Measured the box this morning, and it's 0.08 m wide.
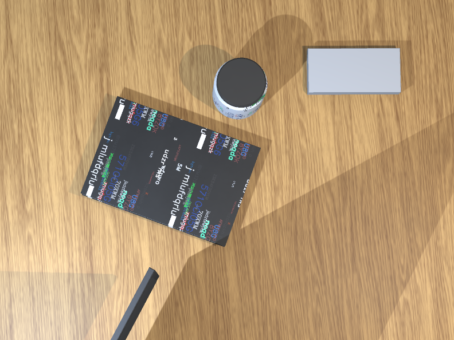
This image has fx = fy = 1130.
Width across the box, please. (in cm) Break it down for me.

Real size ≈ 8.0 cm (as stated)
There's nothing to calculate: the width is 8.0 cm.
